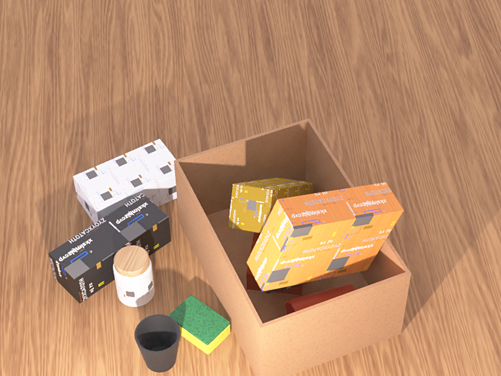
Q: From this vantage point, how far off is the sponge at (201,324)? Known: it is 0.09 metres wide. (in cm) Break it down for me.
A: Physical size ≈ 9.0 cm, as given
Edges: (188, 339), (210, 308)
Size in the image = √((210 - 188)² + (339 - 308)²) = 38 px
Focal length ≈ 1110 px
Depth = focal length · physical size / size in the image = 1110 · 9.0 / 38 = 262.9 cm
